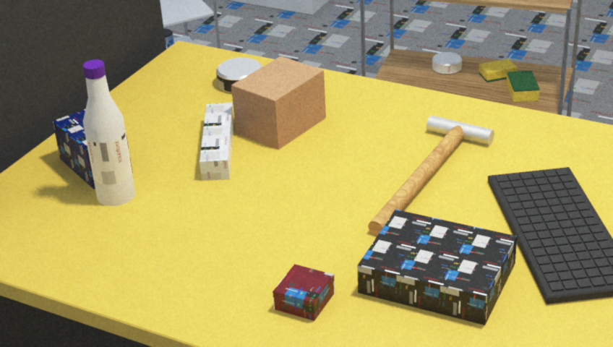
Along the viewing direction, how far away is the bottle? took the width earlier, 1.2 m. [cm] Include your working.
1.2 m can't be right, so I'll go by the picture.
True size ≈ 5.9 cm
Opposite edges: (85, 136), (124, 129)
Apparent size = √((124 − 85)² + (136 − 129)²) = 40 px
Focal length ≈ 1070 px
Distance = focal length × true size / apparent size = 1070 × 5.9 / 40 = 157.8 cm
